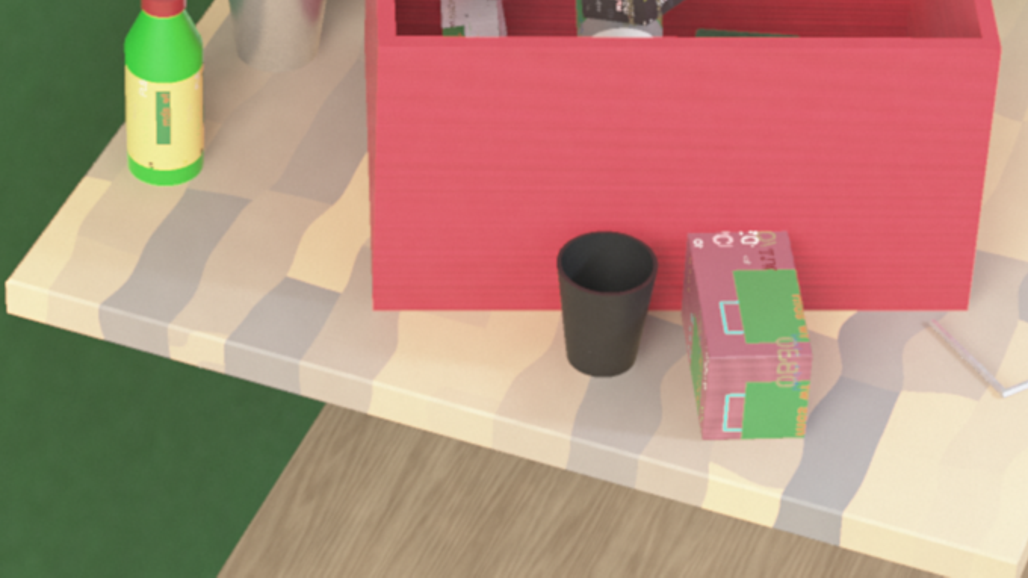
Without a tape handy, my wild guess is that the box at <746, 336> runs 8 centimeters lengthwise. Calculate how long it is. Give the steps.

Depth ≈ 297.5 cm
Opposite edges: (729, 233), (763, 437)
Apparent size = sqrt((763 - 729)^2 + (437 - 233)^2) = 207 px
Focal length ≈ 4560 px
Actual size = depth * apparent size / focal length = 297.5 * 207 / 4560 = 13.5 cm
